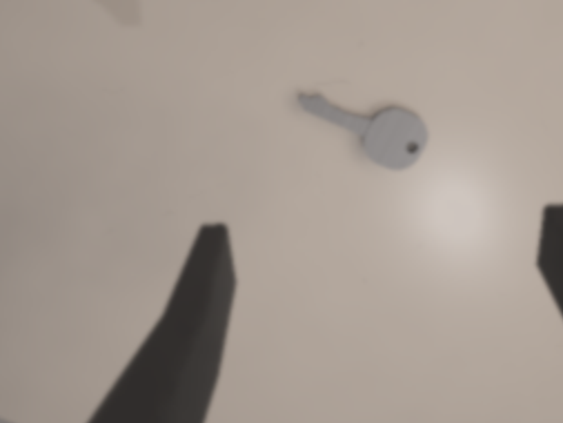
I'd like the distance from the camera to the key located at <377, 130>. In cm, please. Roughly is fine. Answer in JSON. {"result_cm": 19}
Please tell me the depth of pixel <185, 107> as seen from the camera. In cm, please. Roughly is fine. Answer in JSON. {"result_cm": 19}
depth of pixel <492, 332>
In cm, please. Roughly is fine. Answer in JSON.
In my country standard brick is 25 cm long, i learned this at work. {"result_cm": 24}
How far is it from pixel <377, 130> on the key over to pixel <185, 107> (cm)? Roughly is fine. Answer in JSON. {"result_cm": 6}
